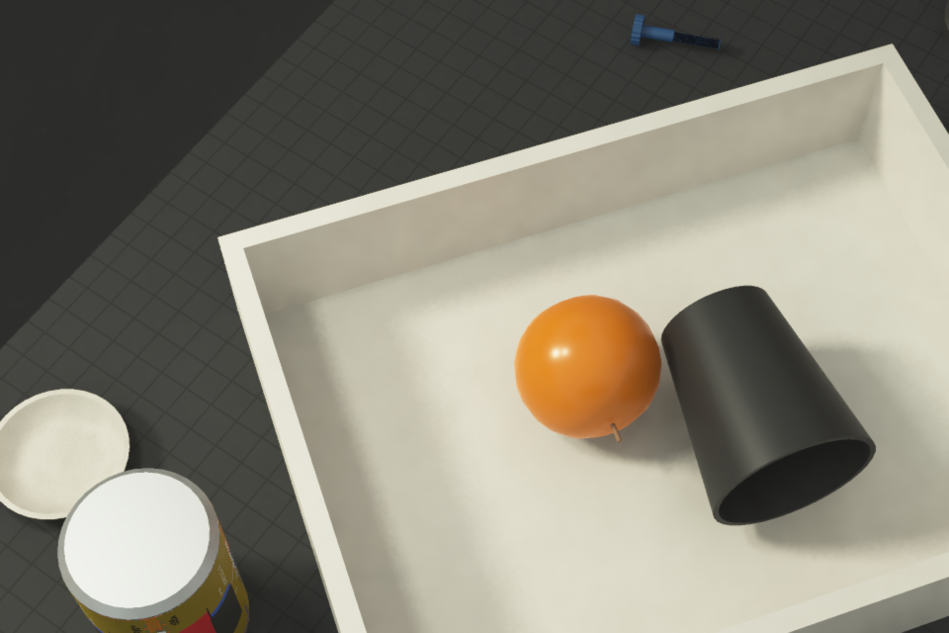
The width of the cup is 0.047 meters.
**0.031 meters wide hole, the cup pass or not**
no

